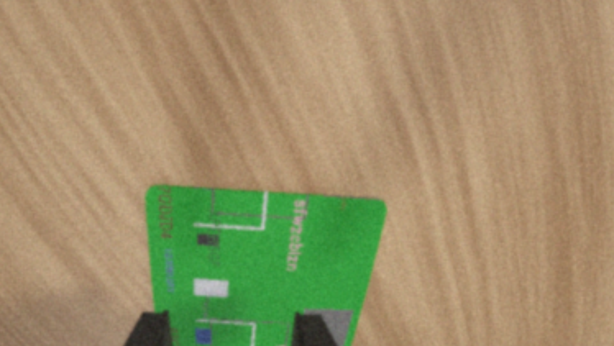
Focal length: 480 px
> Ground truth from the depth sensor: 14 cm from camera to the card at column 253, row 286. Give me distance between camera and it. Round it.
14 cm
